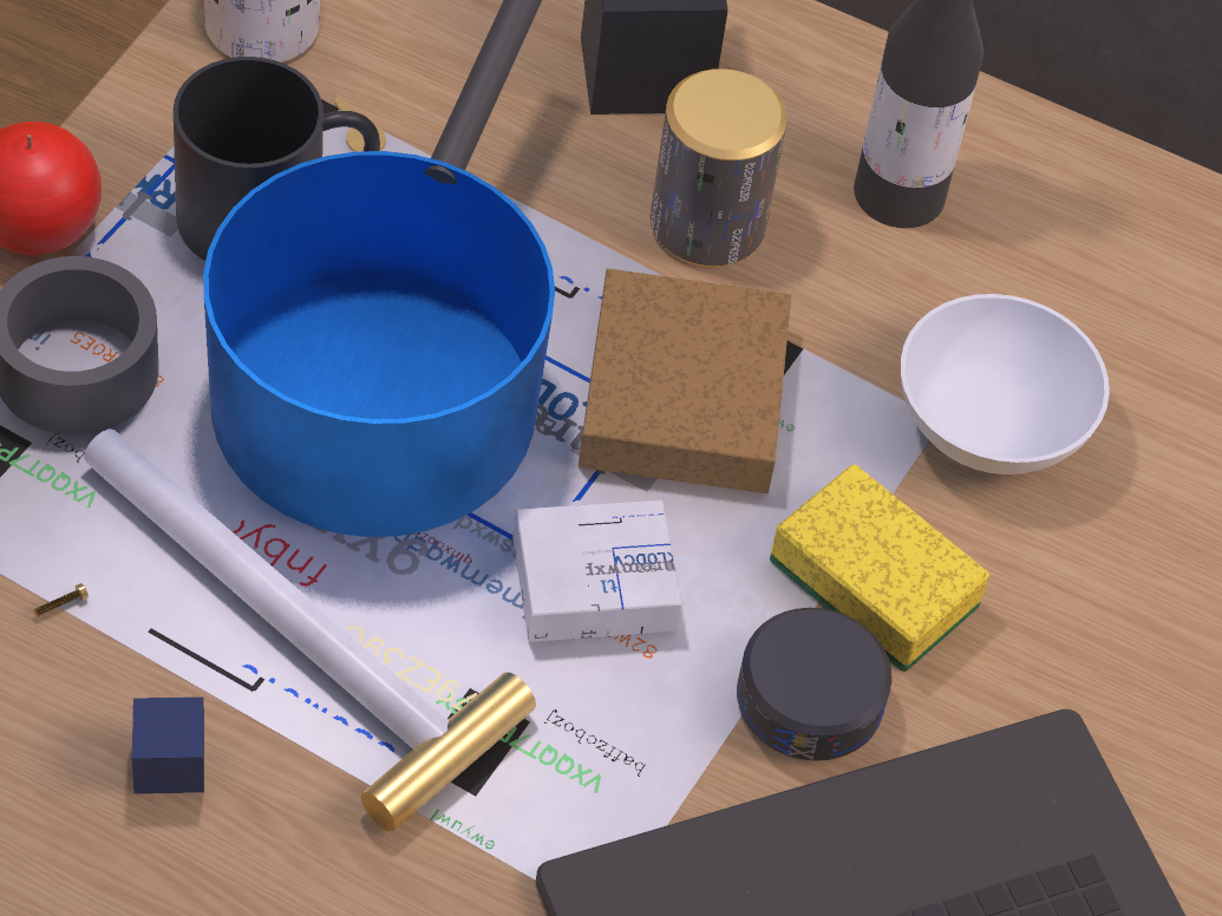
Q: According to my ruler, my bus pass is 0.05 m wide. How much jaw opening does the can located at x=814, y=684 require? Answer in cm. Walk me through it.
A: Depth ≈ 179.7 cm
Opposite edges: (740, 667), (886, 700)
Span in the image = √((886 - 740)² + (700 - 667)²) = 150 px
Focal length ≈ 3210 px
Physical span = depth × span in the image / focal length = 179.7 × 150 / 3210 = 8.4 cm
